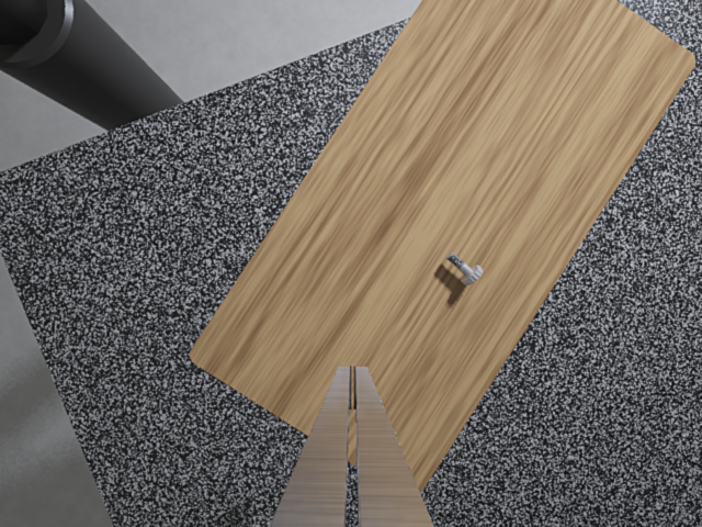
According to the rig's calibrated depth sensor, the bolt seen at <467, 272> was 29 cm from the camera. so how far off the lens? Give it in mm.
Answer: 290 mm
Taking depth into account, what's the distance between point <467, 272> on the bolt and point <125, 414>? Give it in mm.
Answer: 375 mm
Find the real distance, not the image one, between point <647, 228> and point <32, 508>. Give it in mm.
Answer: 2047 mm
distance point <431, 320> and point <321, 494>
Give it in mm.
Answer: 243 mm
